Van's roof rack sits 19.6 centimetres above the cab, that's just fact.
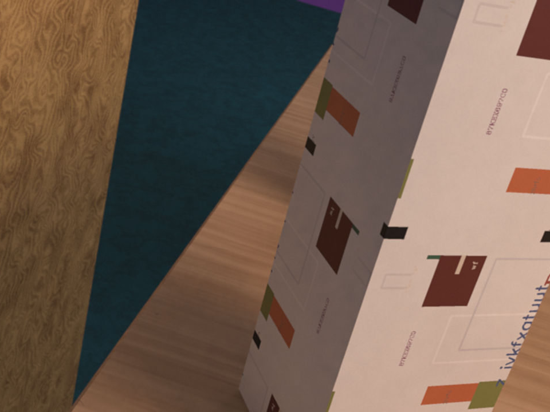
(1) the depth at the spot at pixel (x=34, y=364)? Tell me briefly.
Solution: 100.2 centimetres from the camera.
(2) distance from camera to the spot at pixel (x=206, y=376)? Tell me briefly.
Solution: Maybe 36.6 centimetres.
